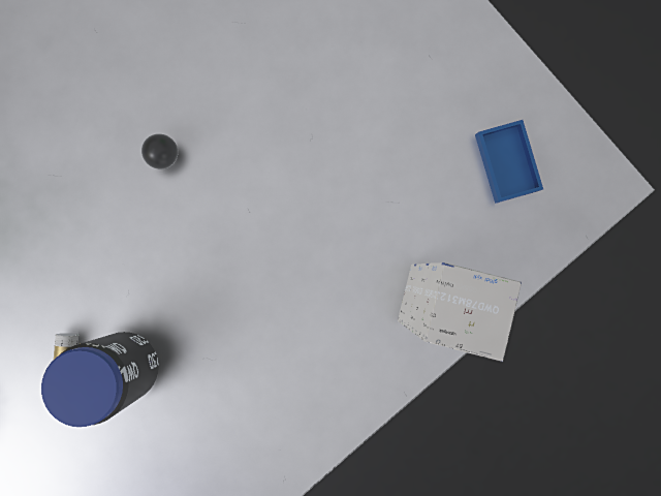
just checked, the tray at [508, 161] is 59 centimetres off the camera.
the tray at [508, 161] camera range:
59 centimetres.
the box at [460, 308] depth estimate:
42 centimetres.
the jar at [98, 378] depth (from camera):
48 centimetres.
